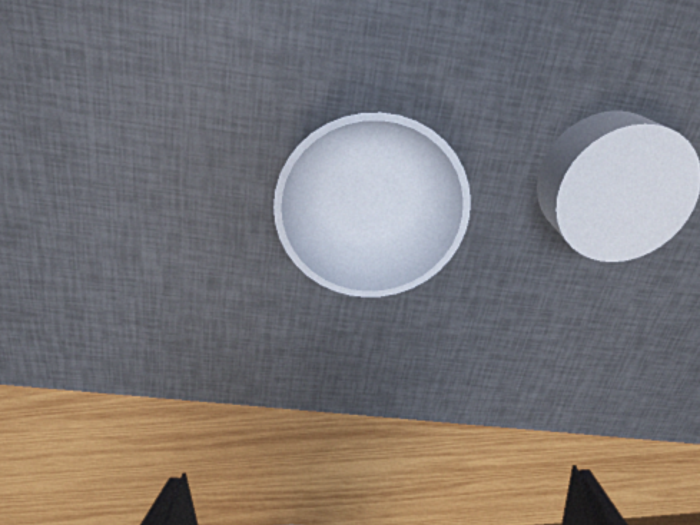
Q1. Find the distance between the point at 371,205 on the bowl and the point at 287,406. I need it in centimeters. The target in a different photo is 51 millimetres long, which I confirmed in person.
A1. 12.7 cm

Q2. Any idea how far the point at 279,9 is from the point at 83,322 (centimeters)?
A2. 17.6 cm

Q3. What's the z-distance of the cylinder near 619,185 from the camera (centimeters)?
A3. 22.8 cm

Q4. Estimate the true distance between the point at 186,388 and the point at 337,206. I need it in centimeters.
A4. 13.2 cm

